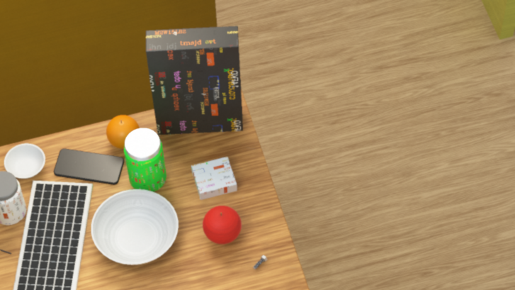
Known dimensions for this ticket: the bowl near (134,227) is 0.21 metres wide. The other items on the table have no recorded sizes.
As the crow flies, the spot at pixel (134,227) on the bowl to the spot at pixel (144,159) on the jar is 0.18 metres.
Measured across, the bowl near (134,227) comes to 0.21 metres.
